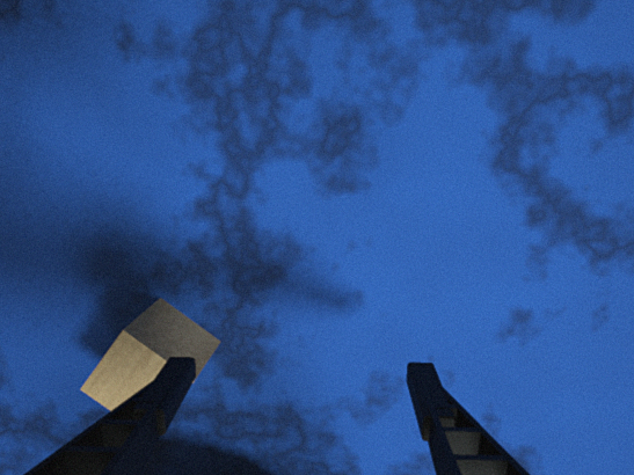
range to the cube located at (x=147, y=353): 0.195 m
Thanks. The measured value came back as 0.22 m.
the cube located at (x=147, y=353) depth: 0.22 m
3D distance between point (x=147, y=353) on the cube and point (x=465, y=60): 0.197 m
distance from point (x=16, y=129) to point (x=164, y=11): 0.097 m
